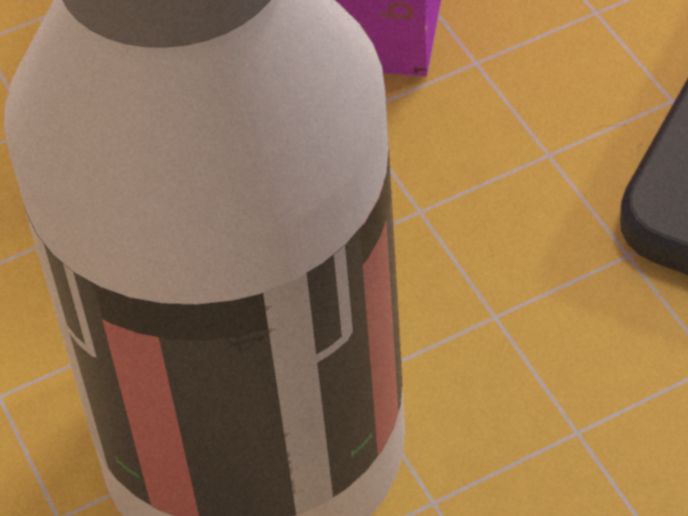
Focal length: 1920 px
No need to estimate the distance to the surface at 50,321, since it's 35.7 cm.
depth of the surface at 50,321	35.7 cm
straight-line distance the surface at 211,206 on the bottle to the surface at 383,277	4.4 cm
